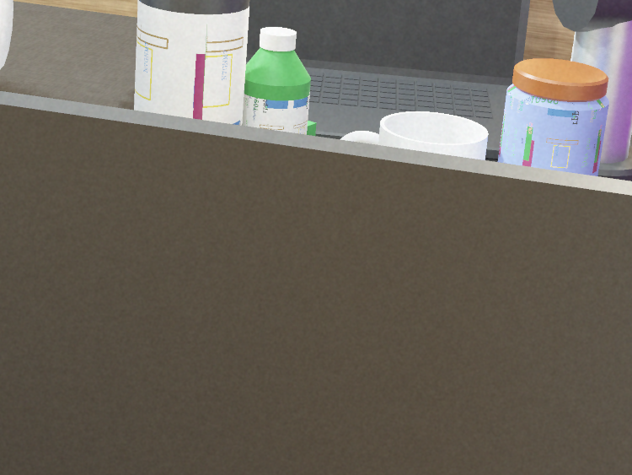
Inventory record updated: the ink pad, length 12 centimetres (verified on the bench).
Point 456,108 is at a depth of 145.9 centimetres.
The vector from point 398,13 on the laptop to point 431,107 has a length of 13.9 centimetres.
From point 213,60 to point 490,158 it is 32.3 centimetres.
